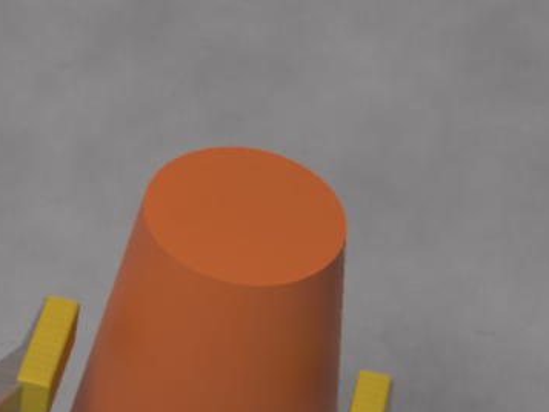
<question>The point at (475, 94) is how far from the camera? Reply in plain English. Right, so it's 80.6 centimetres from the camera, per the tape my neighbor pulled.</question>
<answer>The distance between the lens and the point at (475, 94) is 80.6 centimetres.</answer>
